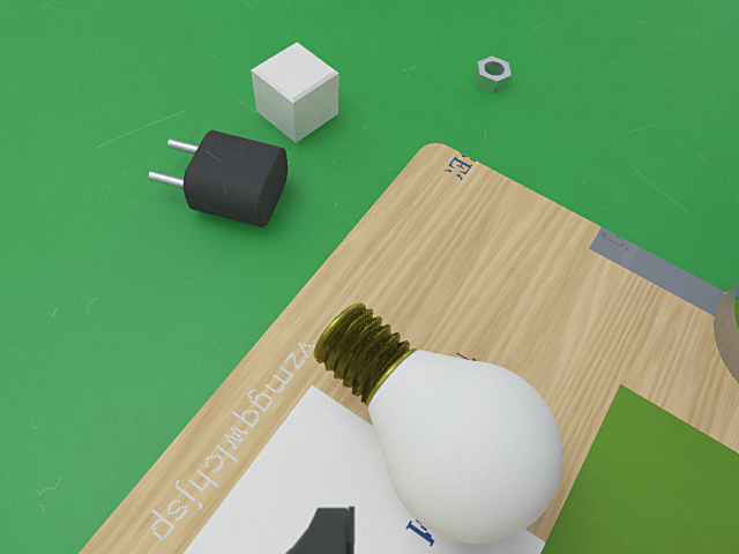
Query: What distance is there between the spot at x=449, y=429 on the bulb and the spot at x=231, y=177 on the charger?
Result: Approximately 136 millimetres
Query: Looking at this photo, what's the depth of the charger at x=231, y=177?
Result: Approximately 243 millimetres
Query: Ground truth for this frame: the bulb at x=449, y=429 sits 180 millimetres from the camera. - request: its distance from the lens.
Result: 180 millimetres
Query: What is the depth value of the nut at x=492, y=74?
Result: Approximately 343 millimetres
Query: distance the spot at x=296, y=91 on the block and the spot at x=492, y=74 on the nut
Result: Approximately 122 millimetres
